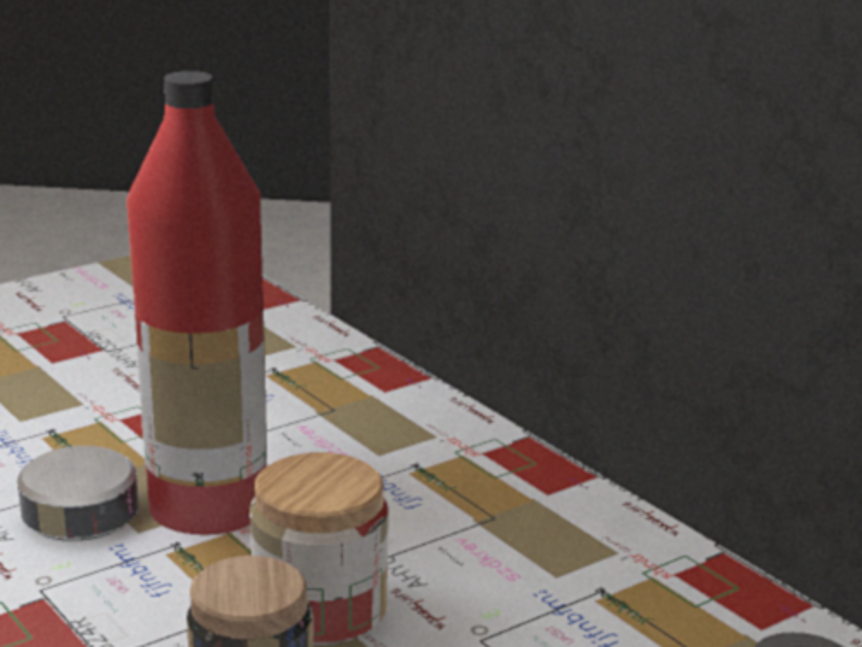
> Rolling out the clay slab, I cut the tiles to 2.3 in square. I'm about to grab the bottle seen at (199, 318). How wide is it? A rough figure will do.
3 in.
